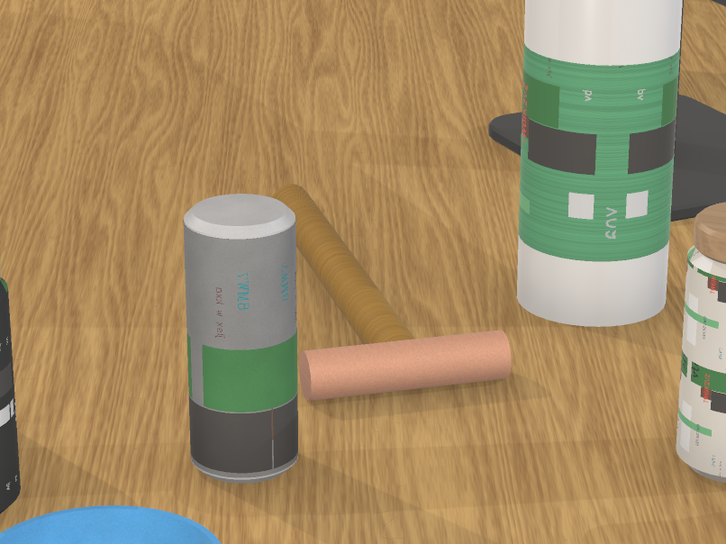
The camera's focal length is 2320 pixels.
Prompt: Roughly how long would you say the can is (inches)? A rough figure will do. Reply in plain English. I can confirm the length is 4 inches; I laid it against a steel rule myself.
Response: Along its longest axis, the can measures 4 inches.

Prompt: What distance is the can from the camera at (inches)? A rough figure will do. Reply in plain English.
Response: The z-distance from the camera to the can is 31 inches.

